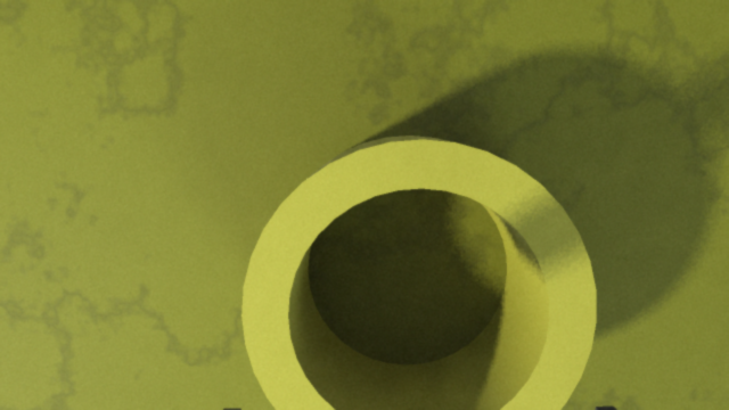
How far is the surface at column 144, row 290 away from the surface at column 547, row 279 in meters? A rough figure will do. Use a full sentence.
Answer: Between the surface at column 144, row 290 and the surface at column 547, row 279, the distance is 0.15 meters.
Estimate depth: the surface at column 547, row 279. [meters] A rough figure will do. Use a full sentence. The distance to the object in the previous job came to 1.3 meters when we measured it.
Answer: The distance from the camera to the surface at column 547, row 279 is 0.15 meters.
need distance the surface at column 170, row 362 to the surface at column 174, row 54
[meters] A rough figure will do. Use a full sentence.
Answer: The segment joining the surface at column 170, row 362 and the surface at column 174, row 54 has a length of 0.12 meters.
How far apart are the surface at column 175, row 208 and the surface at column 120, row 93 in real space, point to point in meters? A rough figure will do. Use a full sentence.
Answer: Measured in 3D, the distance from the surface at column 175, row 208 to the surface at column 120, row 93 is 0.05 meters.
